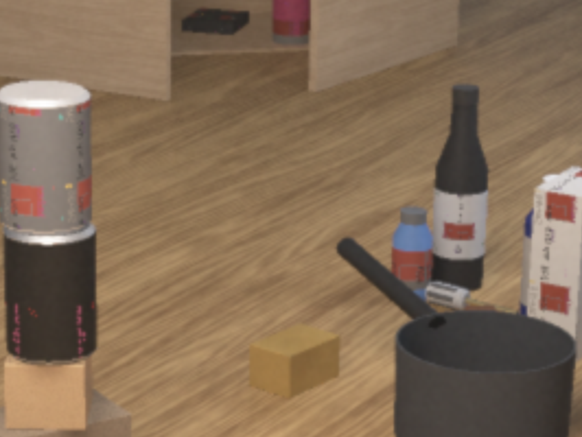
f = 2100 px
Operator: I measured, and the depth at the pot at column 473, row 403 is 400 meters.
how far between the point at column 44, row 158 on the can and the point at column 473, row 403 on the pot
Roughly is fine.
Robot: 0.5 meters
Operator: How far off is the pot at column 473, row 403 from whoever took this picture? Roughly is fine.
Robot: I think there's been a mix-up: it looks like 1.9 meters, not 400 meters.
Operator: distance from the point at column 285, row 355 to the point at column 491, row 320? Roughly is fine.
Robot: 0.2 meters
